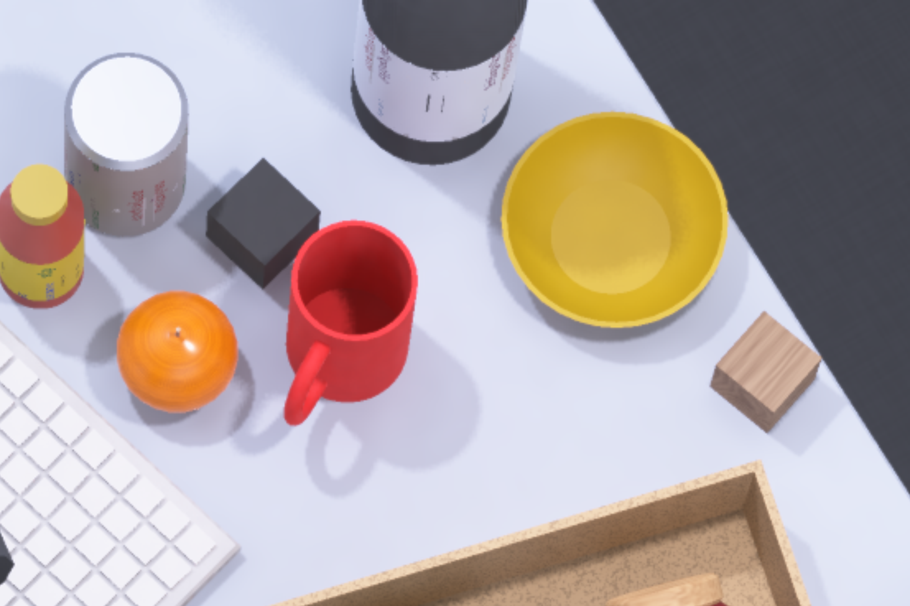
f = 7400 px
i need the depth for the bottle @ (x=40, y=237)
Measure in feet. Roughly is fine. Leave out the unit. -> 13
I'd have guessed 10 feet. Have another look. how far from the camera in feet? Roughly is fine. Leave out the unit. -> 13
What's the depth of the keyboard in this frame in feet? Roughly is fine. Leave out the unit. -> 13
